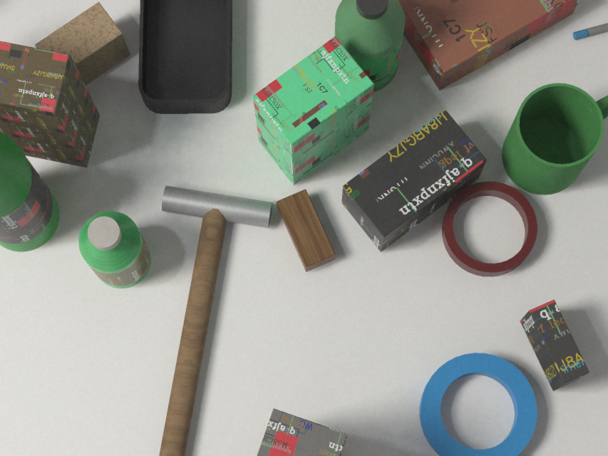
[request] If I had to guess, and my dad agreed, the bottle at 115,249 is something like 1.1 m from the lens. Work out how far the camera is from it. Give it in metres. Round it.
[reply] 1.4
